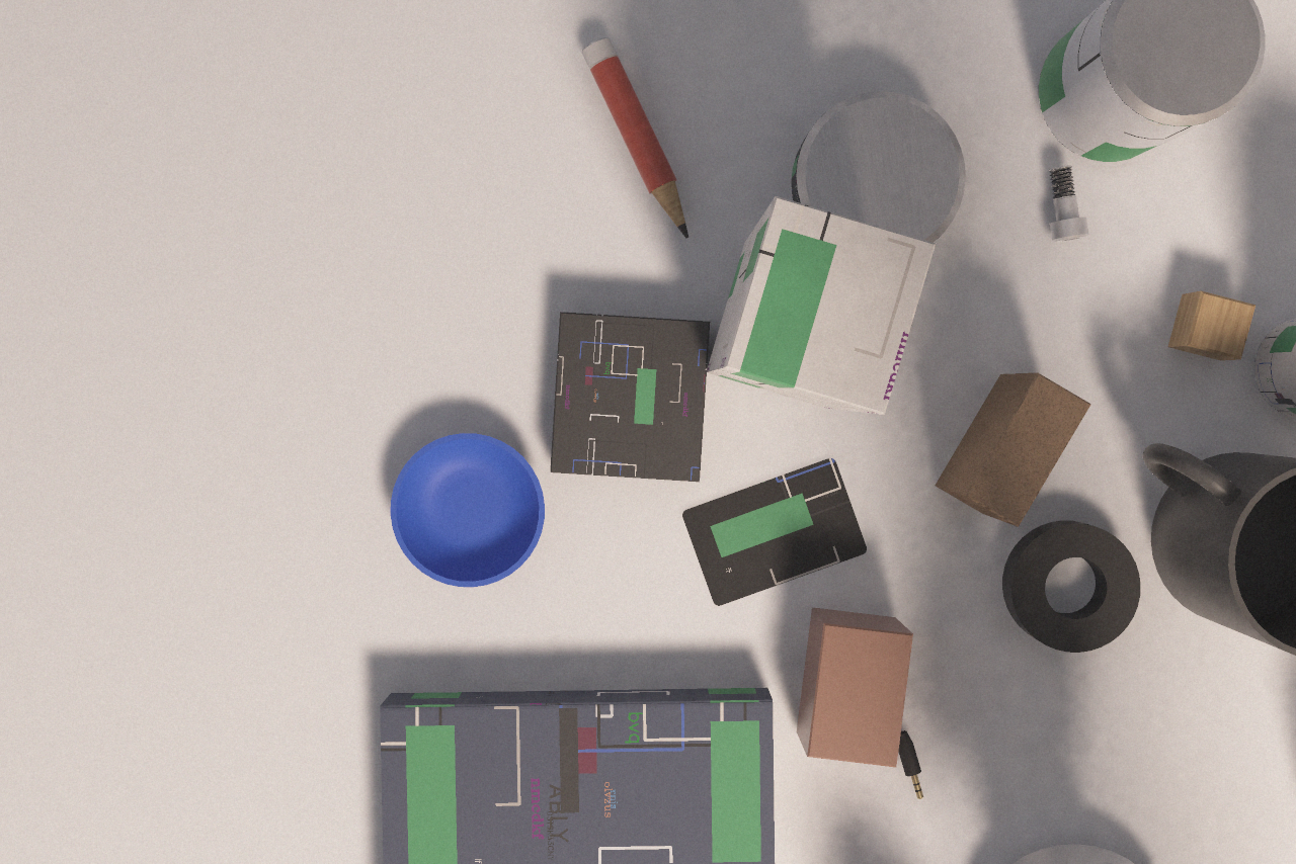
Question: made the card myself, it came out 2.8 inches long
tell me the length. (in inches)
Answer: 2.8 inches

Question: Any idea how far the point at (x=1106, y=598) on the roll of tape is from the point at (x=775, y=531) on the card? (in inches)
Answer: roughly 5.6 inches

